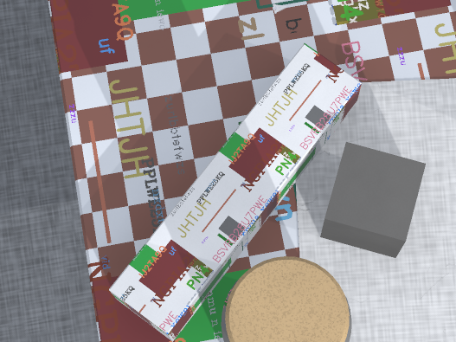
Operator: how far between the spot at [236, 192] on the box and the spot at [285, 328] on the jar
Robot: around 5.5 inches
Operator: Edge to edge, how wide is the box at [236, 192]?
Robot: around 1.9 inches
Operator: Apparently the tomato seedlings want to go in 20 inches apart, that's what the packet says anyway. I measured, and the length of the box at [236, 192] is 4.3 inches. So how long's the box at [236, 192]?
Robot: 4.3 inches
